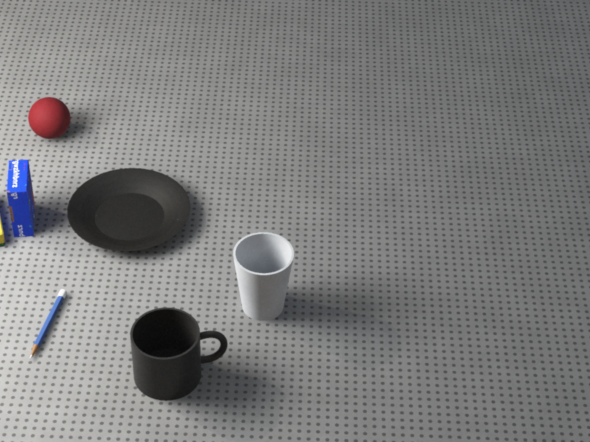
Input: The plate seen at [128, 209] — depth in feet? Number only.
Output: 6.6
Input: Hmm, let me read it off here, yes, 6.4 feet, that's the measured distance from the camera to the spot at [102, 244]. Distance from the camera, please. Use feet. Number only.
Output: 6.4
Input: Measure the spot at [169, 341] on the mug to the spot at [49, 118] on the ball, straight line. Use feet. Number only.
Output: 1.6
